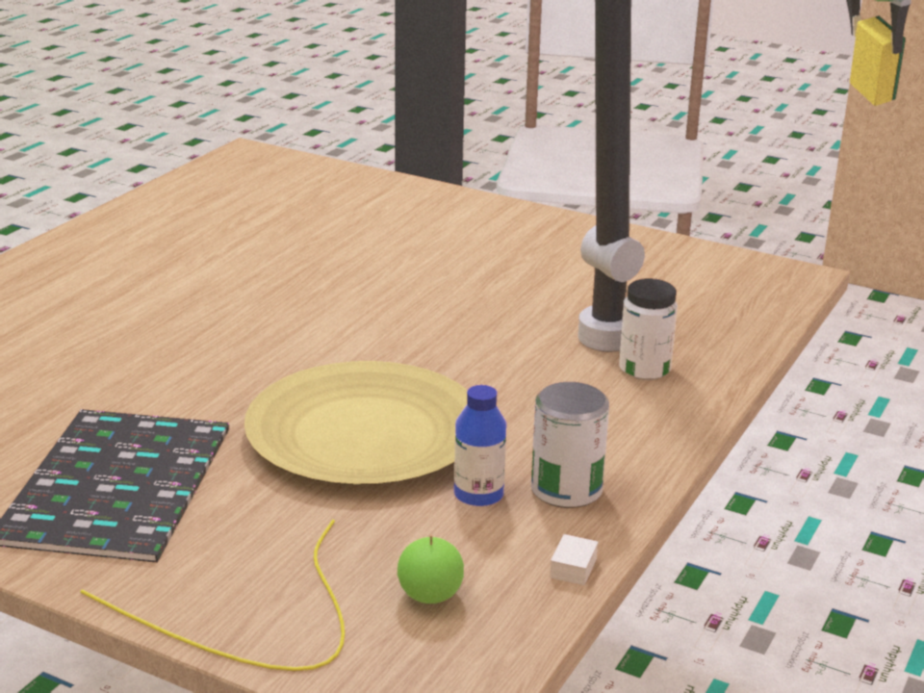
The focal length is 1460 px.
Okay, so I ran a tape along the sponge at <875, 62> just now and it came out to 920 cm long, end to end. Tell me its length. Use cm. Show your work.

920 cm can't be right, so I'll go by the picture.
Depth ≈ 186.2 cm
Edge pixels: (871, 102), (883, 19)
Apparent span = √((883 − 871)² + (102 − 19)²) = 84 px
Real span = depth × apparent span / focal length = 186.2 × 84 / 1460 = 10.7 cm
